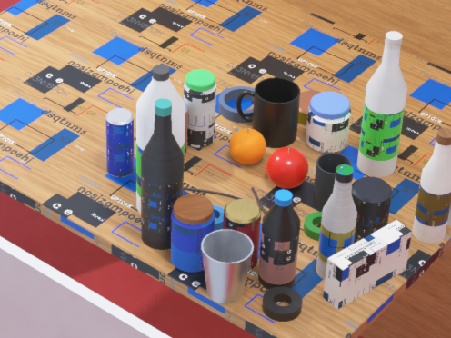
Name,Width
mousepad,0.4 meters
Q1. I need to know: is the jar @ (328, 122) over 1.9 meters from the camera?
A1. Yes

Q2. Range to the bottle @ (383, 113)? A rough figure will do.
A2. ~2.6 meters

